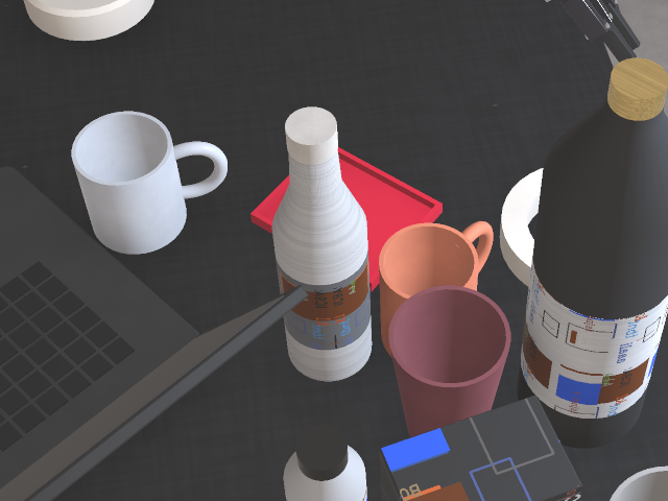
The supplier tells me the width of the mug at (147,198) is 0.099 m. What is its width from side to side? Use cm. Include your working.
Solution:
Real size = 9.9 cm (your figure)
So the width is 9.9 cm.
